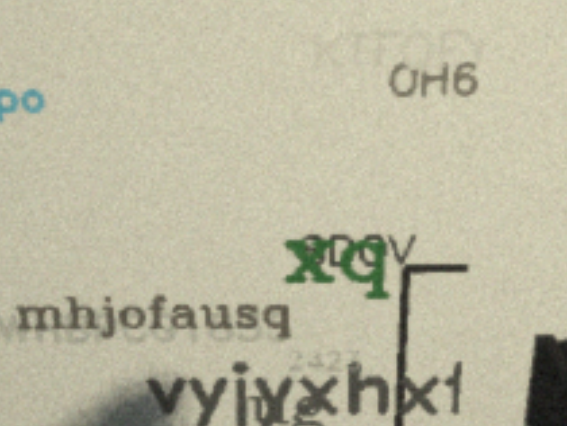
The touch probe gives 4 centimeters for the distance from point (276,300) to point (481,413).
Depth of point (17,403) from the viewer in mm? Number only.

150

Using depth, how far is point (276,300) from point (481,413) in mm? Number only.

40

